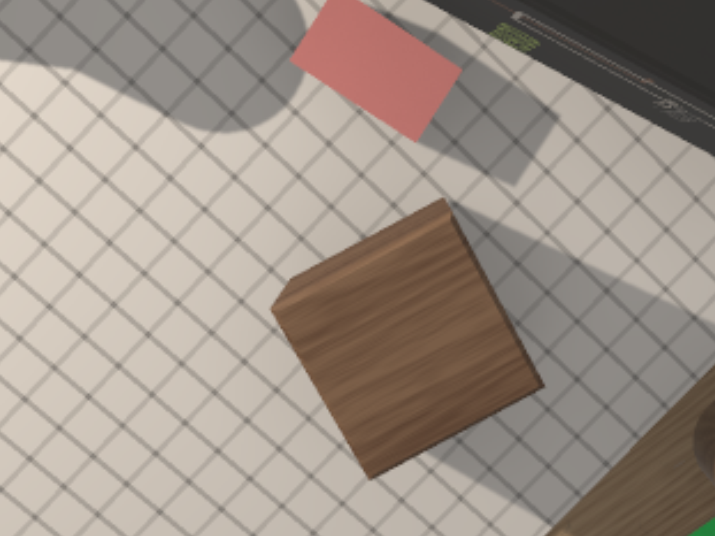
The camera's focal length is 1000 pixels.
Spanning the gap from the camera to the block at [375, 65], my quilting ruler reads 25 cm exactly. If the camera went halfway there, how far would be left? 12.5 cm
